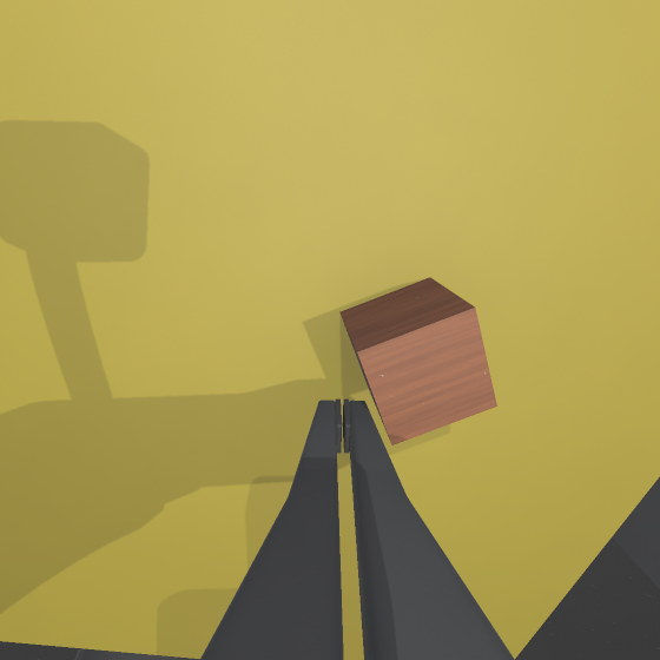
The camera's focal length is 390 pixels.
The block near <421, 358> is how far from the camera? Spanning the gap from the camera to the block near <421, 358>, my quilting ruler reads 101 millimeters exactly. The answer is 101 millimeters.
